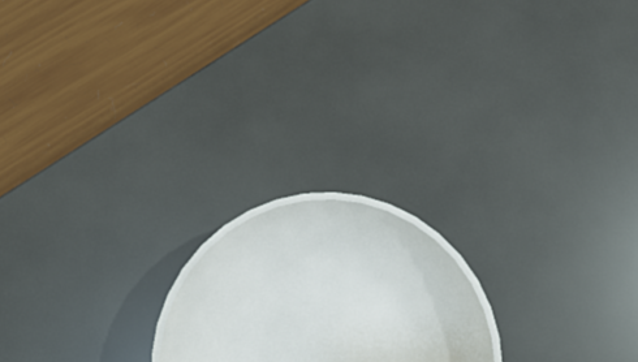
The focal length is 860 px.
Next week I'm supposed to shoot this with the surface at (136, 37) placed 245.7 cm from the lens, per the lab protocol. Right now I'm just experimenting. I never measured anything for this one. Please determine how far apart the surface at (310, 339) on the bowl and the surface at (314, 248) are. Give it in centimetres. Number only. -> 4.1
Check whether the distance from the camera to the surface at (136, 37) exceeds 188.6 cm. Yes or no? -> No
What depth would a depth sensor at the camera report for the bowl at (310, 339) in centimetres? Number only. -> 39.2
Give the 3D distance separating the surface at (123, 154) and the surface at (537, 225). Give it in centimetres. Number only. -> 20.3
